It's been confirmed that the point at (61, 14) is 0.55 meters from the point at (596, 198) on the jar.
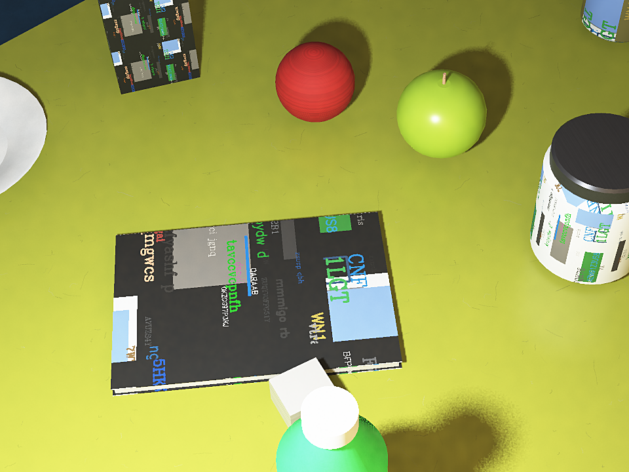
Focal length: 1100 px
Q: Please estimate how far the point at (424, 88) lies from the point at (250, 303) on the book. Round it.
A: Approximately 0.22 meters
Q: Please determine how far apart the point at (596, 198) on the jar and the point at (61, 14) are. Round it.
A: 0.55 meters
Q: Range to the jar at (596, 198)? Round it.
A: Approximately 0.74 meters
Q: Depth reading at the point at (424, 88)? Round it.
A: Approximately 0.86 meters
